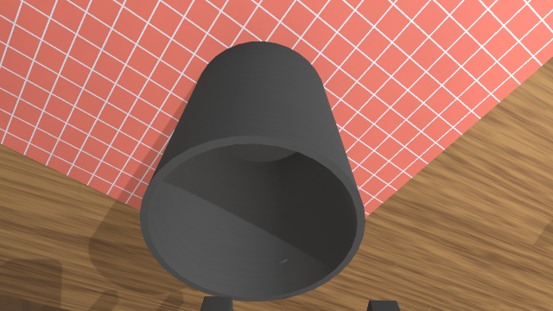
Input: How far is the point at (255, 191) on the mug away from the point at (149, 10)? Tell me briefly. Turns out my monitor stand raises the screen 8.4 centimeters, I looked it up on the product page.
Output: Approximately 12 centimeters.
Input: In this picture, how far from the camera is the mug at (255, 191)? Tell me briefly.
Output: I'd say 22.1 centimeters.
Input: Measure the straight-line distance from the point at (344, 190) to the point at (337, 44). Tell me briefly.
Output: It's about 9.6 centimeters.
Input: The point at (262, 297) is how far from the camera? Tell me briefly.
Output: Roughly 15.8 centimeters from the viewpoint.
